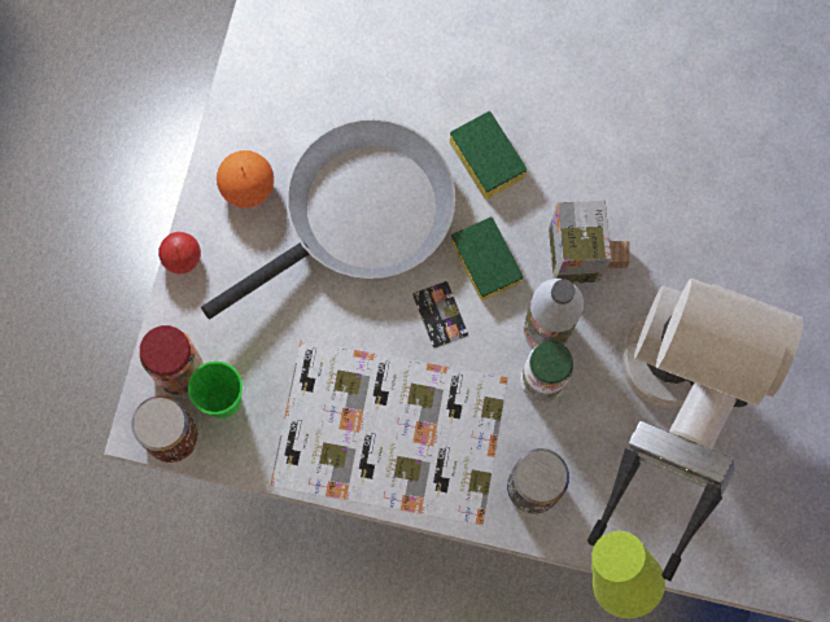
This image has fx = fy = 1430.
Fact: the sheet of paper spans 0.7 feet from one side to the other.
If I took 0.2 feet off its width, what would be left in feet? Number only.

0.5

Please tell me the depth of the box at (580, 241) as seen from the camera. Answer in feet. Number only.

6.6

